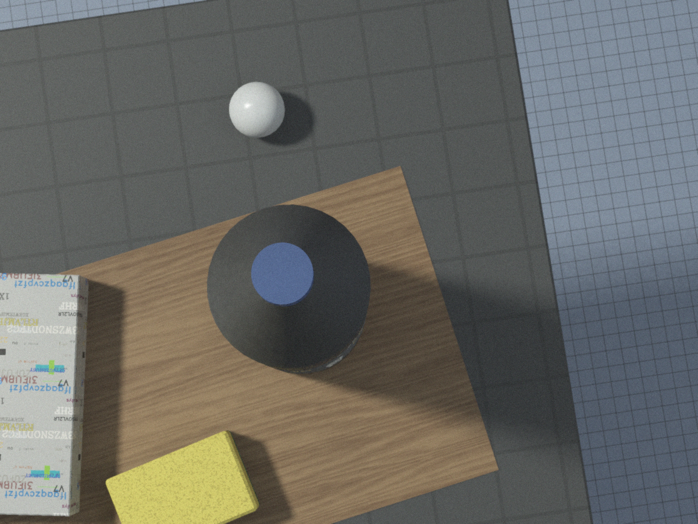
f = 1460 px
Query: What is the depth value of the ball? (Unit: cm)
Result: 98.7 centimeters.
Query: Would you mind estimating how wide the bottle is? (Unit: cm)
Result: 8.7 centimeters.
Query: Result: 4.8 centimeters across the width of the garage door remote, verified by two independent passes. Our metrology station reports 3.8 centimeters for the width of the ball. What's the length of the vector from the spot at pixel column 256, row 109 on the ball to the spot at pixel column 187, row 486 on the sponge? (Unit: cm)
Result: 25.9 centimeters.
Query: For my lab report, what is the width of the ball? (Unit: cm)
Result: 3.8 centimeters.
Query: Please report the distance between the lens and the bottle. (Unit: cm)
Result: 70.7 centimeters.
